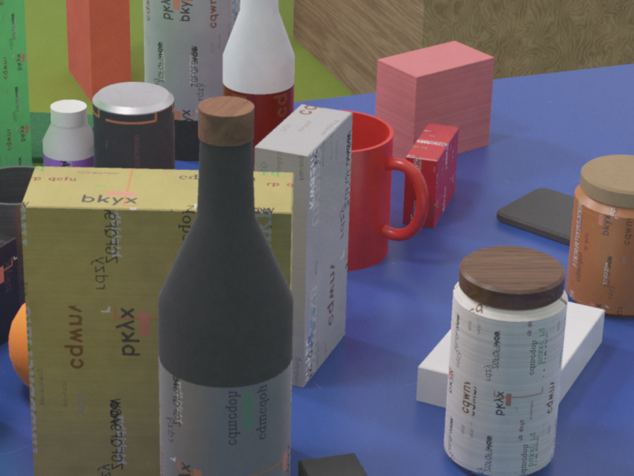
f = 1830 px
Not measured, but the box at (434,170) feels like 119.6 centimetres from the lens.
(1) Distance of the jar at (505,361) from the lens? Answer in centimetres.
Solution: 116.2 centimetres
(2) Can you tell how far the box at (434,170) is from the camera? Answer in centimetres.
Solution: 153.3 centimetres
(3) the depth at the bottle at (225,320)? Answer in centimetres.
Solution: 99.3 centimetres
